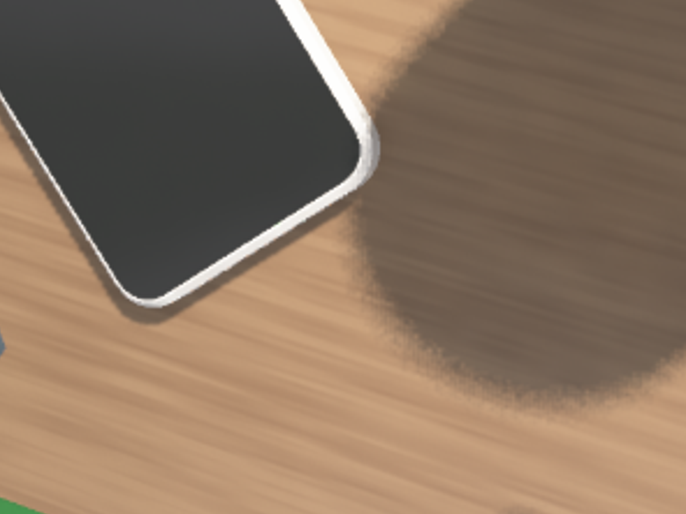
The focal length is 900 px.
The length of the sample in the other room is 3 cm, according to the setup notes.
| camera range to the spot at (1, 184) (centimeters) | 22.1 |
